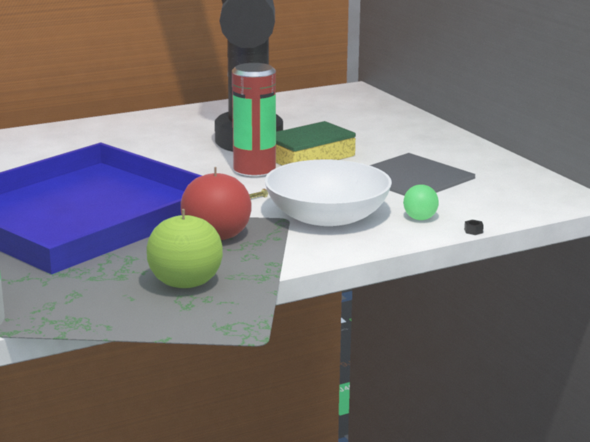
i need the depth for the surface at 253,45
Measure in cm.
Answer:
144.9 cm
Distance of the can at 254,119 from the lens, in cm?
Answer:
137.9 cm
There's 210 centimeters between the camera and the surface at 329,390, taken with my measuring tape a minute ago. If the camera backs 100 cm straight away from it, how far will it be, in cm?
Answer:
310 cm
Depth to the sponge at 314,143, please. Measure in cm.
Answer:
141.7 cm
